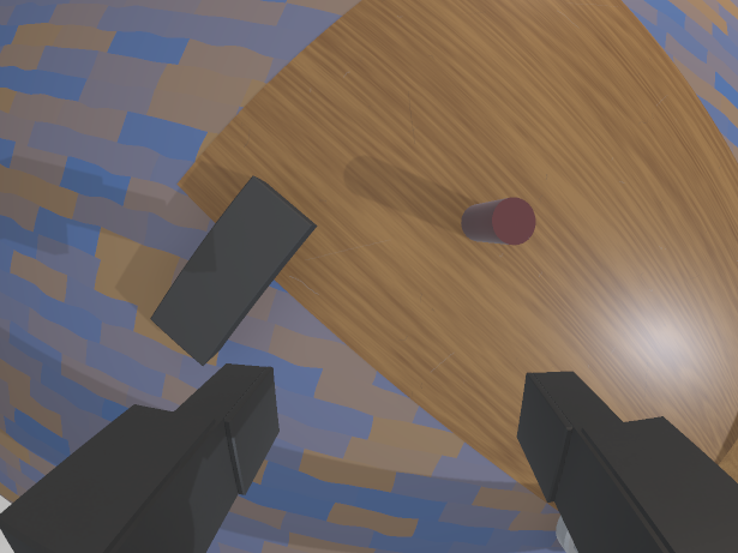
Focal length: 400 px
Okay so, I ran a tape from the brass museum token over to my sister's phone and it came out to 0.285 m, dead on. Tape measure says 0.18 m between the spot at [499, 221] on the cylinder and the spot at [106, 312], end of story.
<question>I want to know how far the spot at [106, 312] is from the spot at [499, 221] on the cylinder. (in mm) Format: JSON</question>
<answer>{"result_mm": 180}</answer>
